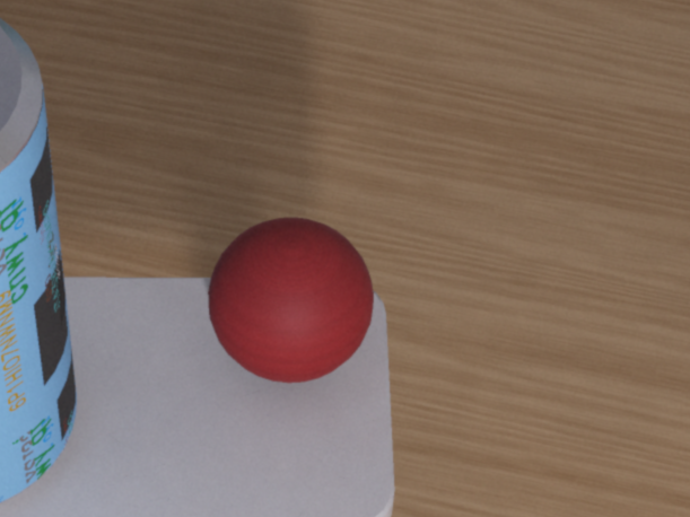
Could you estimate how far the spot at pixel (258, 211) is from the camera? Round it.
roughly 75 cm
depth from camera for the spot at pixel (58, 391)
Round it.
roughly 49 cm
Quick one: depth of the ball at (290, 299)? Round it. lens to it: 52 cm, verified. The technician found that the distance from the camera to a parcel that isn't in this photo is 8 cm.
52 cm
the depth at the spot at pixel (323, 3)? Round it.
roughly 86 cm
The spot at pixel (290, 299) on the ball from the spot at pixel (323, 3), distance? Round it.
roughly 36 cm
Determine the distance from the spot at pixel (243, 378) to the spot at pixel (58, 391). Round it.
roughly 6 cm
